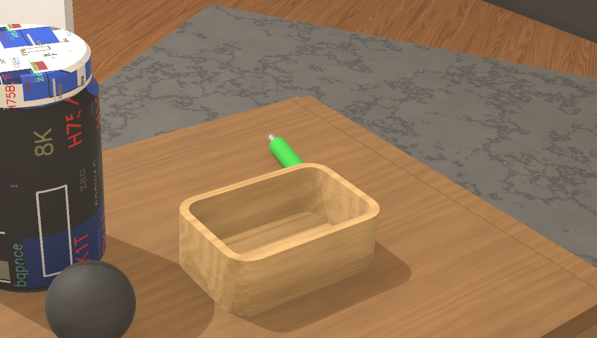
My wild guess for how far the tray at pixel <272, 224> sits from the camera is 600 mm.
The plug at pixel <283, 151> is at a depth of 558 mm.
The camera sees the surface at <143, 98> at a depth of 1295 mm.
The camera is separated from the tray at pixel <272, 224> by 501 mm.
